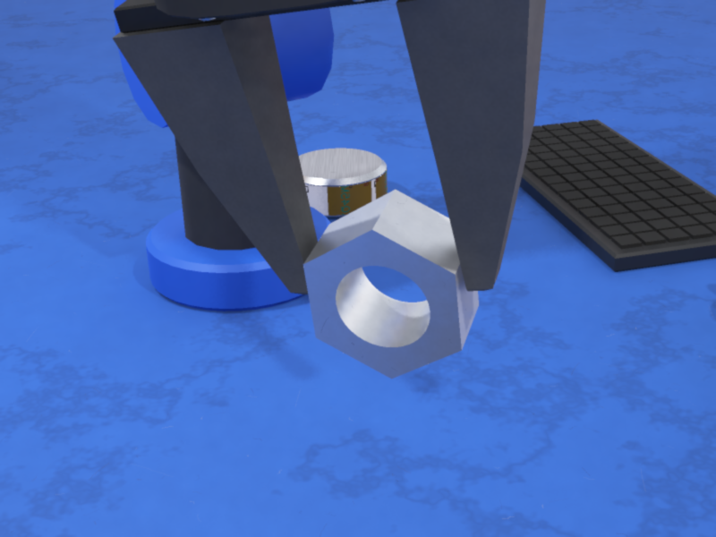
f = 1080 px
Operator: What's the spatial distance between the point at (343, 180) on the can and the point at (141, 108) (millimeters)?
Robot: 197
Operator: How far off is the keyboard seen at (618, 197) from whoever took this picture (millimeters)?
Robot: 860
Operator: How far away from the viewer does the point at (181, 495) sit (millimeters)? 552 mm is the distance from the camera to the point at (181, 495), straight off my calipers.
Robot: 552
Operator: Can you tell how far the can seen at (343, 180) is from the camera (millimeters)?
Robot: 867
